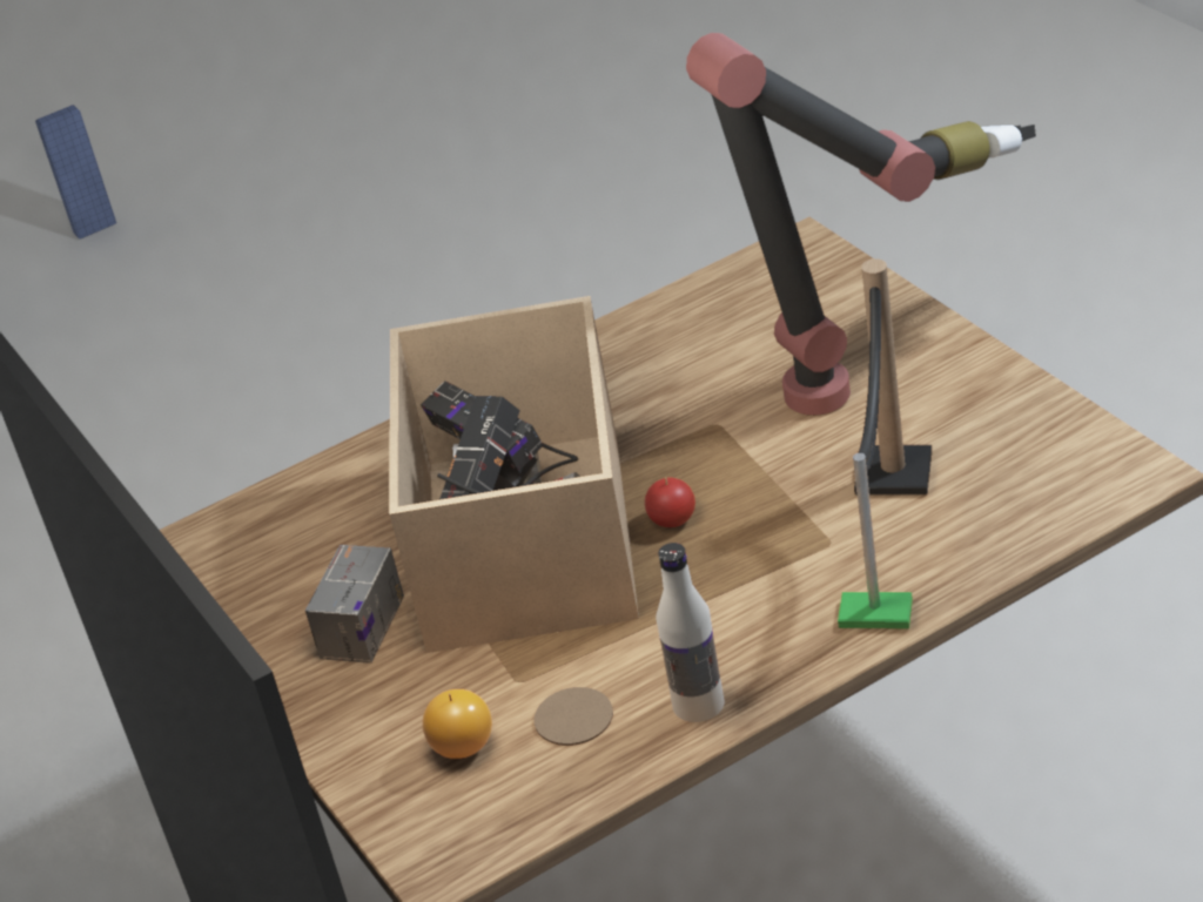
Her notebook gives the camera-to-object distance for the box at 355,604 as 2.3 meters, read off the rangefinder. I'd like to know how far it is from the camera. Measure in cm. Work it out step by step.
Distance from the camera ≈ 230.0 cm (your figure)
So the depth is 230.0 cm.
